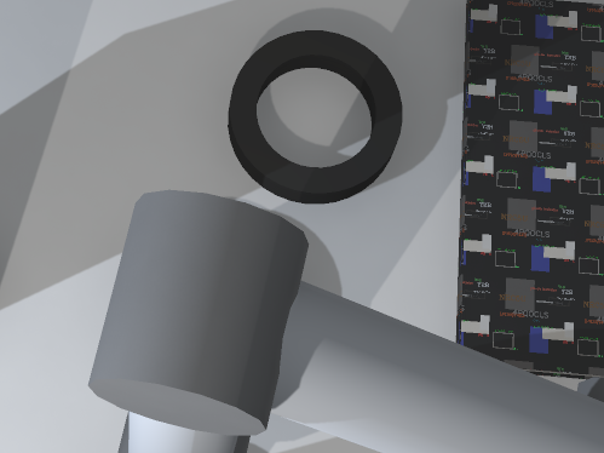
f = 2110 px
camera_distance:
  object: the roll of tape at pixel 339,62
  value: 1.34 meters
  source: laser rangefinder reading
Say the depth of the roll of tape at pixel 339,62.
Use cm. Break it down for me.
Distance = 134.0 cm (from the question)
Answer: 134.0 cm
